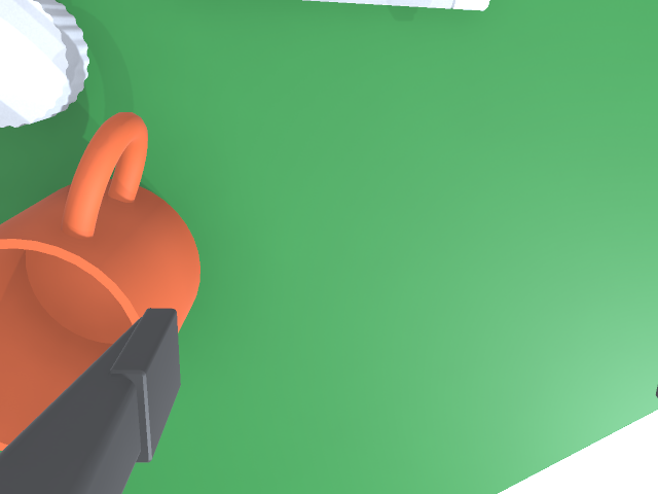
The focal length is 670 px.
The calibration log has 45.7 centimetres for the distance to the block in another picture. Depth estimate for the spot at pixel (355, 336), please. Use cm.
Roughly 29.4 centimetres from the viewpoint.
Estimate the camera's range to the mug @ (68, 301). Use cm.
Its depth is about 28.6 centimetres.
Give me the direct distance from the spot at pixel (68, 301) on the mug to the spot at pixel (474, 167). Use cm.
It's about 17.9 centimetres.
